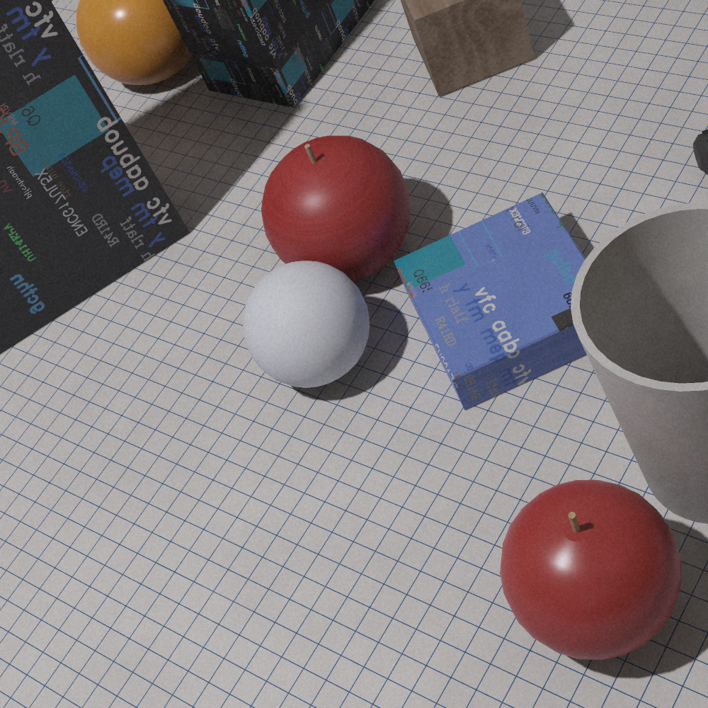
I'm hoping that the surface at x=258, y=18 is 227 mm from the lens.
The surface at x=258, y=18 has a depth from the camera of 648 mm.
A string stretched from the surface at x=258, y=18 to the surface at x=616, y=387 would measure 332 mm.
